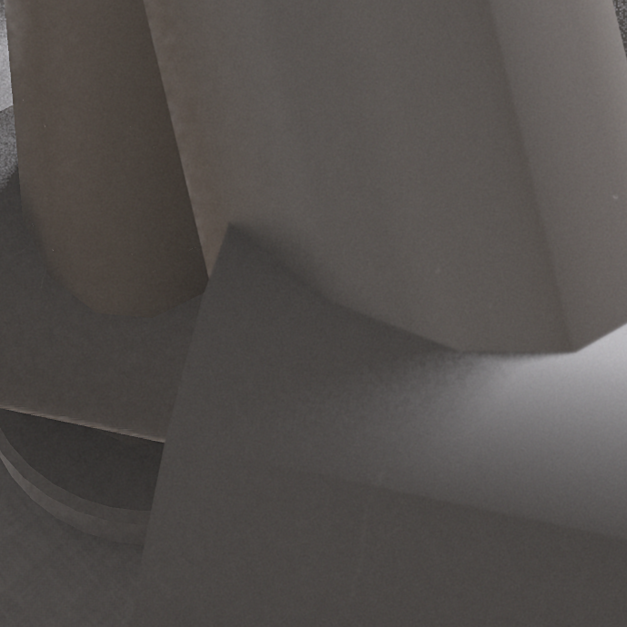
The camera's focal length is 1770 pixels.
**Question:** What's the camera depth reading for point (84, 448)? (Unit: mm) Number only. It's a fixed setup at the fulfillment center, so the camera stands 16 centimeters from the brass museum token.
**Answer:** 644

